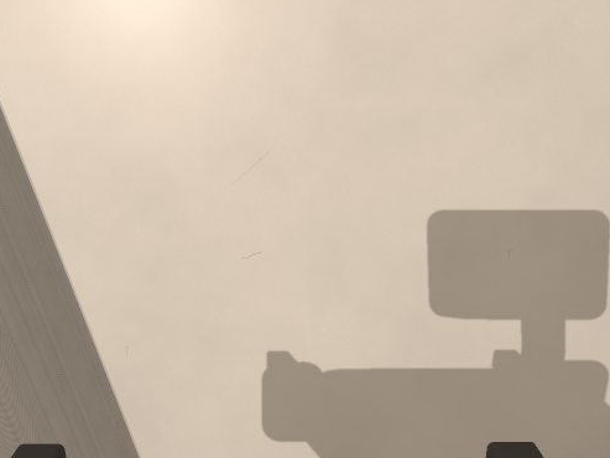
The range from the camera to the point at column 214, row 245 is 24.3 cm.
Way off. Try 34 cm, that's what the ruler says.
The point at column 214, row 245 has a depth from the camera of 34 cm.
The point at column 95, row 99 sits 31.8 cm from the camera.
